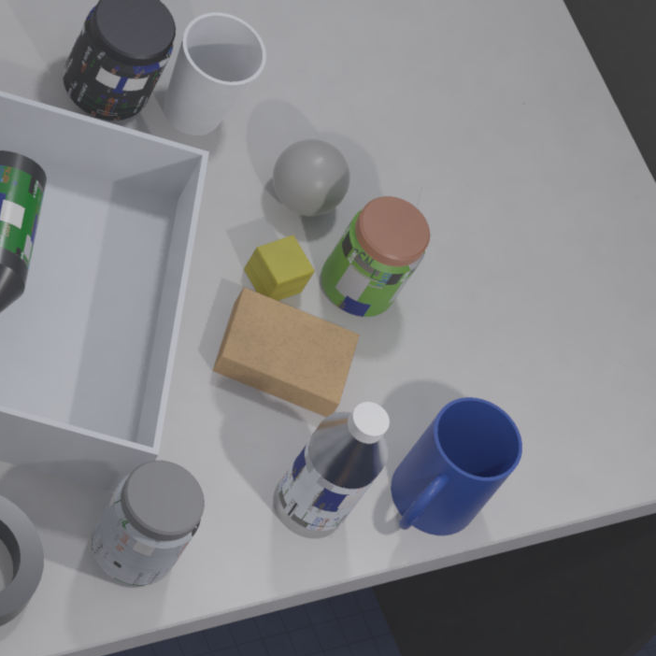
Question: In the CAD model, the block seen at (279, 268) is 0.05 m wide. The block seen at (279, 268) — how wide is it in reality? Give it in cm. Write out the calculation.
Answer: Actual span = 5.0 cm (your figure)
So the width is 5.0 cm.
